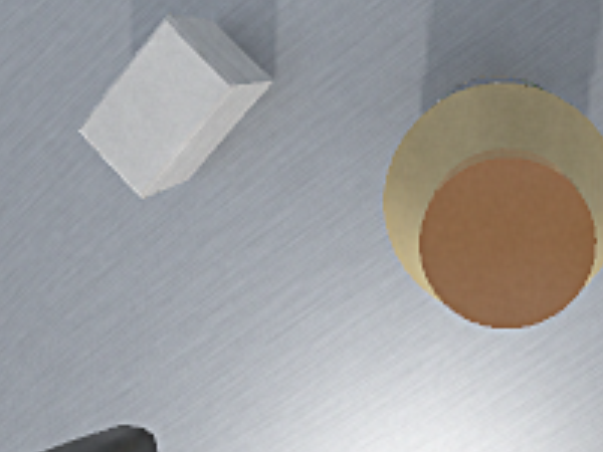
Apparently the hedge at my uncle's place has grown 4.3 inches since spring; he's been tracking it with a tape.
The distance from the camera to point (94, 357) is 11 inches.
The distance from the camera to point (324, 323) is 10 inches.
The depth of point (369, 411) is 10 inches.
